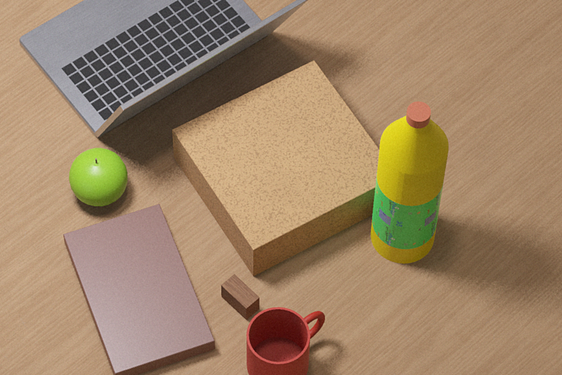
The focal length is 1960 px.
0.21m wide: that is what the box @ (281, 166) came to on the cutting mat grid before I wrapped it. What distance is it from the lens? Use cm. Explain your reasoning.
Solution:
Real span: about 21.0 cm (from the question)
Edge pixels: (207, 206), (362, 125)
Apparent span = sqrt((362 - 207)^2 + (206 - 125)^2) = 175 px
Distance from the camera = focal length * real span / apparent span = 1960 * 21.0 / 175 = 235.2 cm
